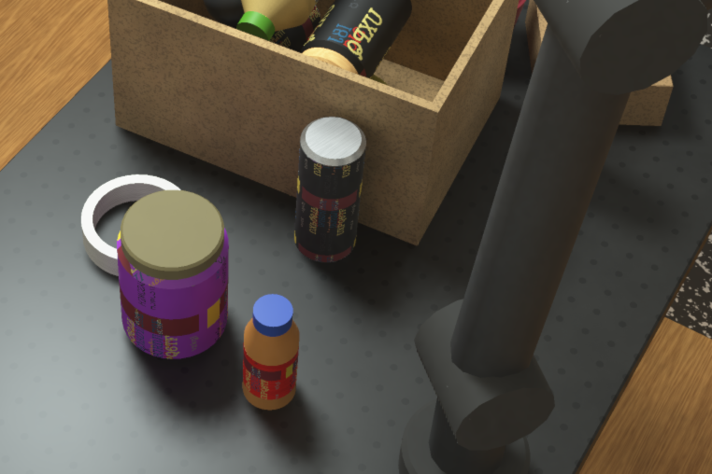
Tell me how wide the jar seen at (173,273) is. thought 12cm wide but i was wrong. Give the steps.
Distance from the camera ≈ 122.4 cm
Edges: (119, 274), (227, 274)
Span in pixels = 227 − 119 = 108 px
Focal length ≈ 1580 px
Actual span = distance from the camera × span in pixels / focal length = 122.4 × 108 / 1580 = 8.4 cm
